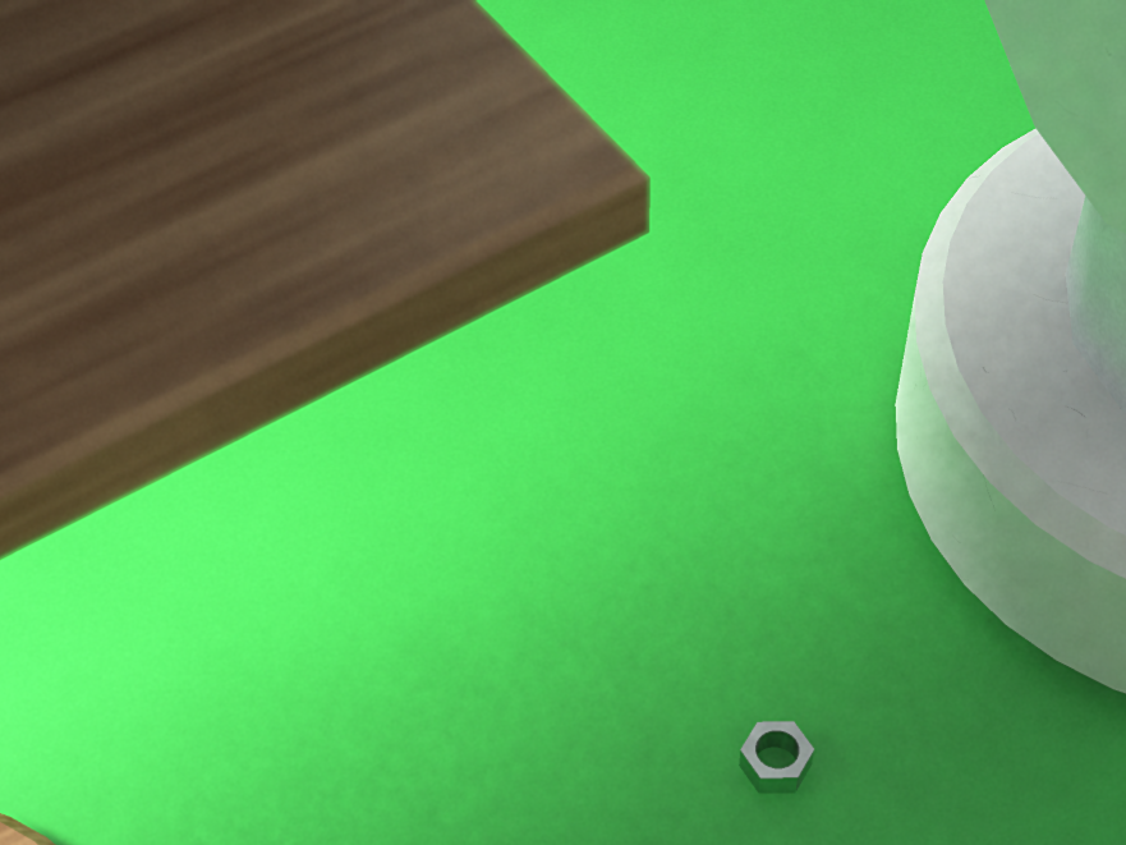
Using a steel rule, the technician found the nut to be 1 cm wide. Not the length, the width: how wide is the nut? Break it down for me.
True size ≈ 1.0 cm (from the question)
There's nothing to calculate: the width is 1.0 cm.
